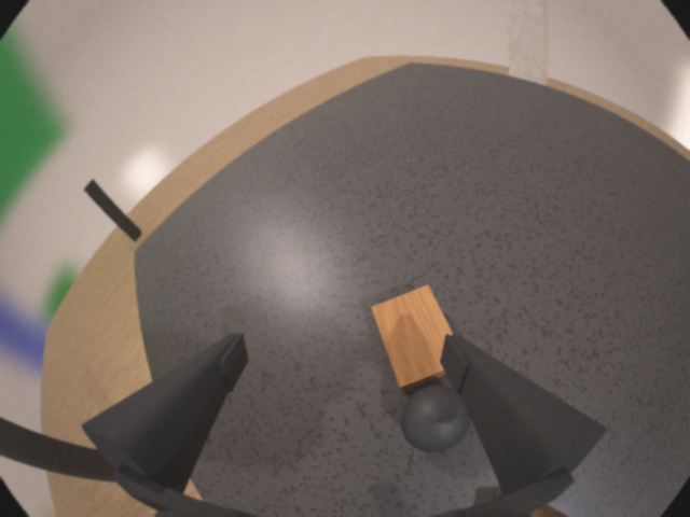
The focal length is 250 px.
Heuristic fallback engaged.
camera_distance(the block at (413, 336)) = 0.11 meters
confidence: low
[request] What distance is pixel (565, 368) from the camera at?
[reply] I'd say 0.12 meters.
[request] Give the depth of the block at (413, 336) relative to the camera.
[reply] The block at (413, 336) sits about 0.14 meters away.
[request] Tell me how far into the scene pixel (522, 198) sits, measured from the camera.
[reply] It's 0.21 meters away.
